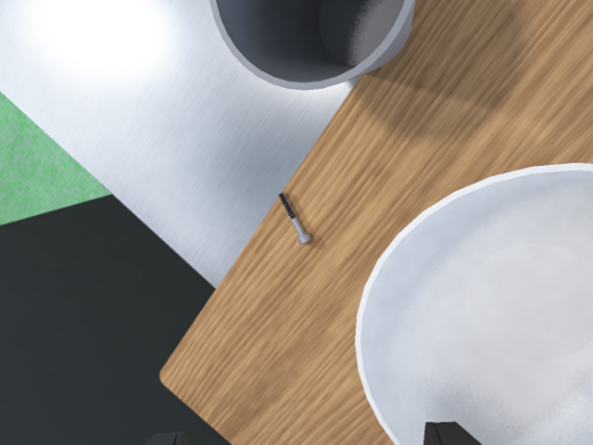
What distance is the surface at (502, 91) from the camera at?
I'd estimate 26.4 cm.
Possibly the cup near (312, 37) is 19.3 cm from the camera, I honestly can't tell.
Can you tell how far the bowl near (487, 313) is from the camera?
About 29.6 cm from the camera.
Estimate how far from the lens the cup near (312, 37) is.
I'd estimate 27.4 cm.
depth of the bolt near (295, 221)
About 32.1 cm.
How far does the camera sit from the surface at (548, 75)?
Estimated at 25.5 cm.
